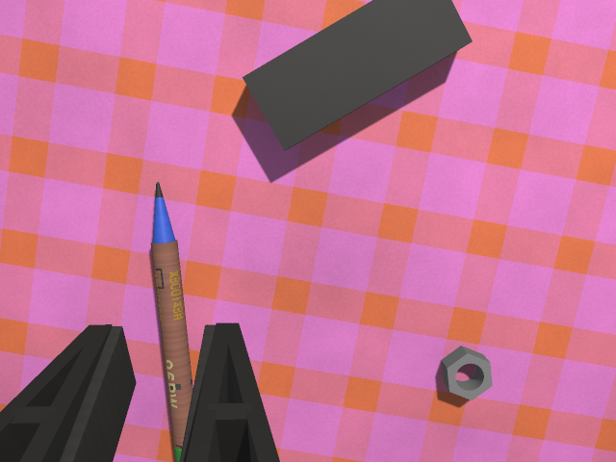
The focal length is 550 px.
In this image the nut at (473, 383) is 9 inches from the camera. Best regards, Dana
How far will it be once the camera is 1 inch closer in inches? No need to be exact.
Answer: 8 inches
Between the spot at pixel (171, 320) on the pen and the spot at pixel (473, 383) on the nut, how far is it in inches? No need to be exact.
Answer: 5 inches
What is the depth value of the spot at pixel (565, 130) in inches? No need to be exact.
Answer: 9 inches
